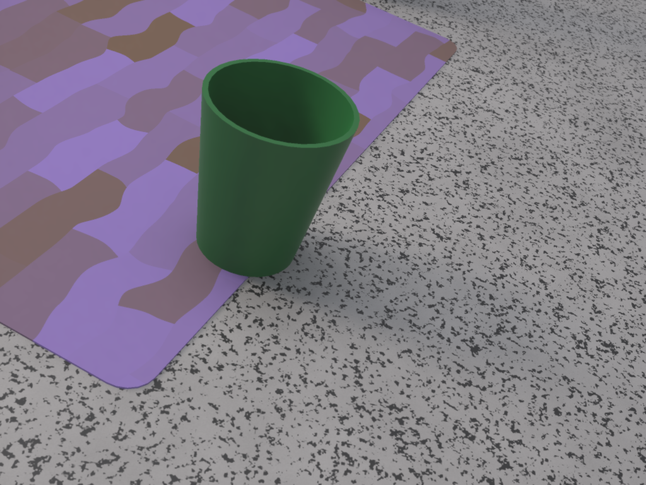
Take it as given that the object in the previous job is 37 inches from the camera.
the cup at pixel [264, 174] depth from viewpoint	17 inches
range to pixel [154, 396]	16 inches
